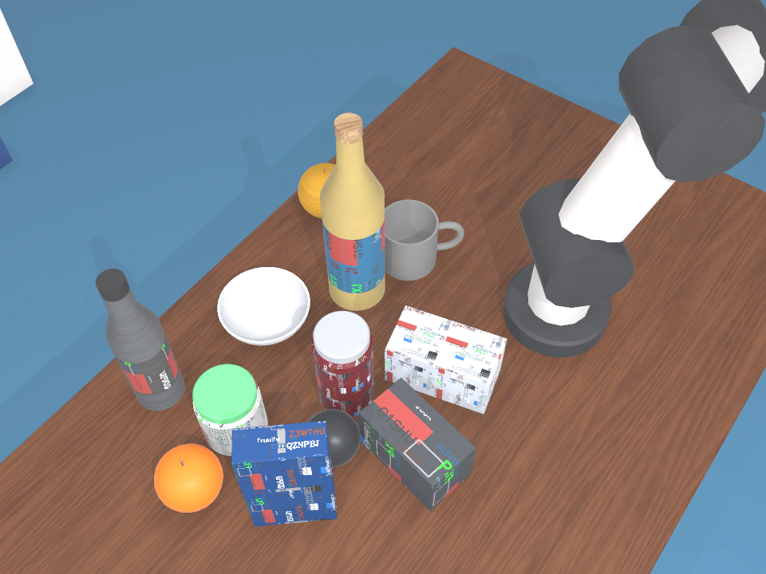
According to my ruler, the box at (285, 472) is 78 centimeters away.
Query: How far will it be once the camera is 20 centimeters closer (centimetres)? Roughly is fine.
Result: 58 centimeters
